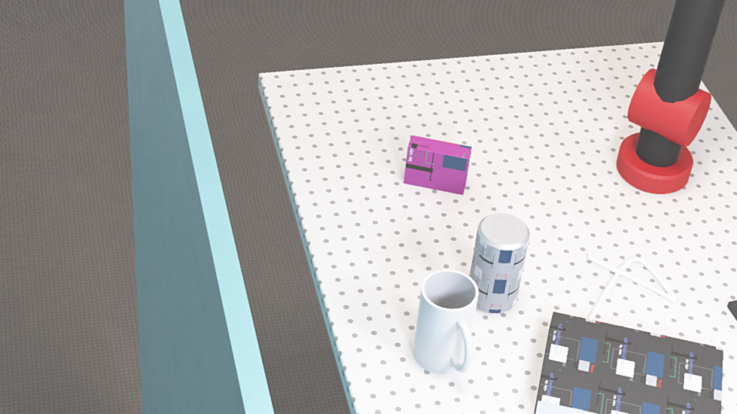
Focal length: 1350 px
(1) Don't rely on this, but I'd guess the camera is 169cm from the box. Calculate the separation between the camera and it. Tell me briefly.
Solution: Roughly 188cm from the viewpoint.
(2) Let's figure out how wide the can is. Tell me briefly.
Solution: Probably around 6cm.
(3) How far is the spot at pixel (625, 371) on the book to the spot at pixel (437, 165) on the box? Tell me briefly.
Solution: Approximately 42cm.
